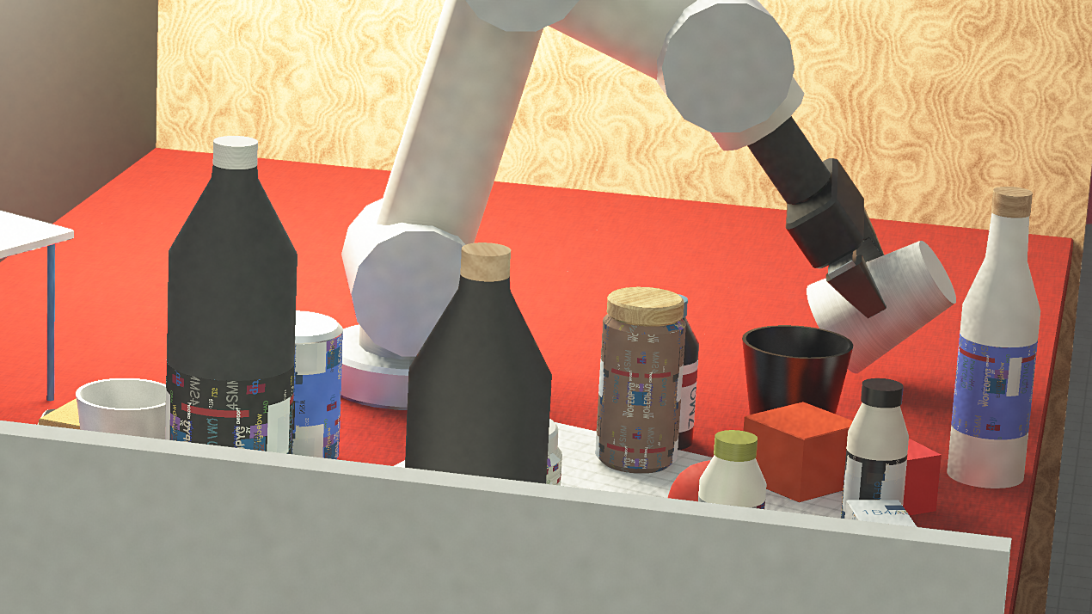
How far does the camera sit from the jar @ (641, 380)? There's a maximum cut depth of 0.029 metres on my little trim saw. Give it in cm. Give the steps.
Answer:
Physical size: about 14.3 cm
Endpoints: (634, 472), (646, 287)
Size in the image = sqrt((646 - 634)^2 + (472 - 287)^2) = 185 px
Focal length: about 3230 px
Depth = focal length * physical size / size in the image = 3230 * 14.3 / 185 = 249.7 cm
